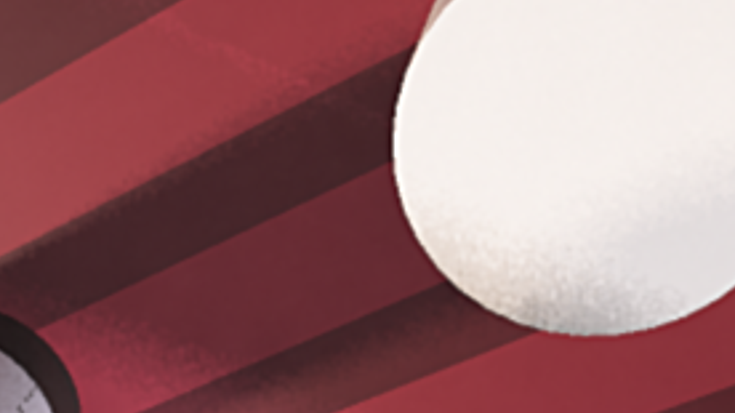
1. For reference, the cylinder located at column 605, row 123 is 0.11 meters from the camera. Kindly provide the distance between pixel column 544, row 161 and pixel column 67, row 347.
approximately 0.133 meters
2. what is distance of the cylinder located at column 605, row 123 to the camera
0.11 meters
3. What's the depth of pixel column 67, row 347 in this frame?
approximately 0.208 meters
